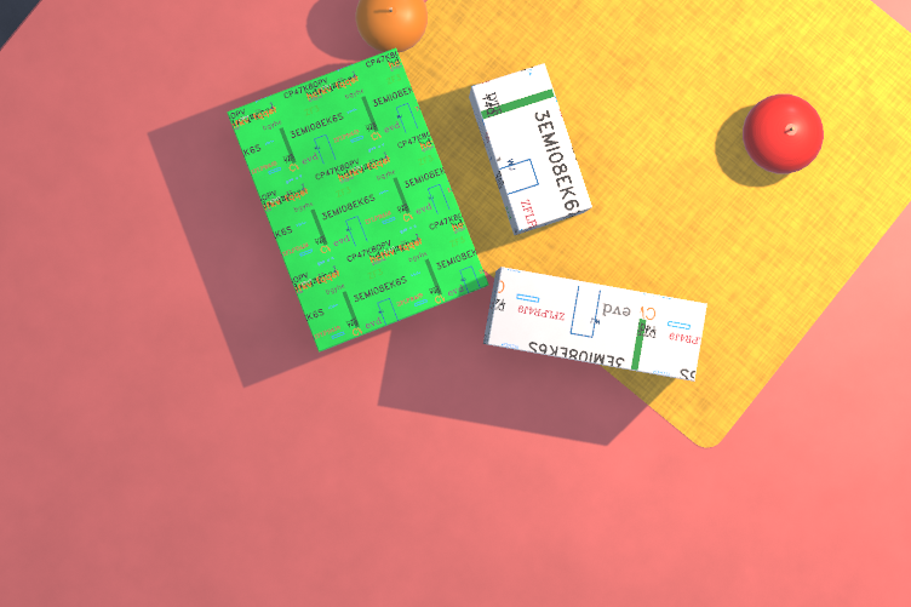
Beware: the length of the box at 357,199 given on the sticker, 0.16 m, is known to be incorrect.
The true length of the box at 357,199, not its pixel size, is 0.21 m.
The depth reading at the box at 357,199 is 1.37 m.
